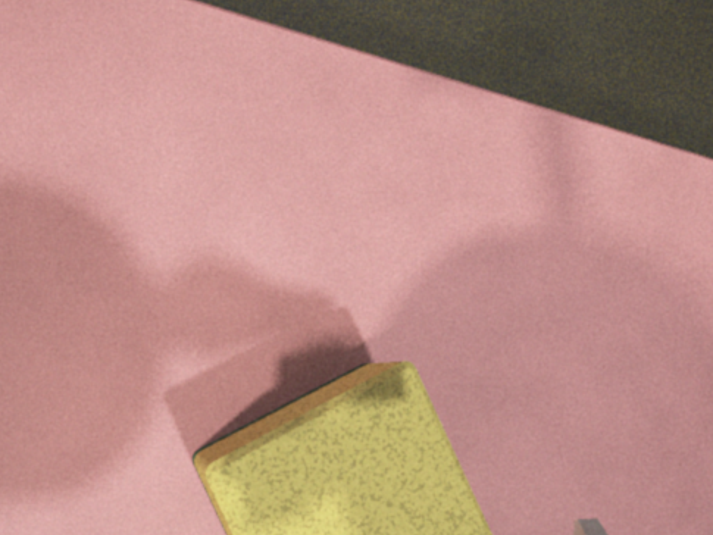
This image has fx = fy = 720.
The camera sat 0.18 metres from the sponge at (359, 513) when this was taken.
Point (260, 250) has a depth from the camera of 0.22 metres.
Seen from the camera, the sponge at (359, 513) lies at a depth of 0.18 metres.
